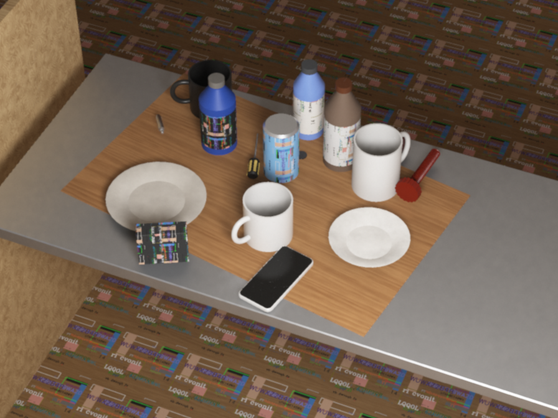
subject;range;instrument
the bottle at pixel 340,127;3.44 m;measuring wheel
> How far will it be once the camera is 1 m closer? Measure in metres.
2.44 m
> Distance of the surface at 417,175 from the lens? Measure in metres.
3.48 m
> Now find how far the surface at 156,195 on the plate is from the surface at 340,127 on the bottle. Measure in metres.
0.49 m
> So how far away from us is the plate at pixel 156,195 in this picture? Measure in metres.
3.49 m
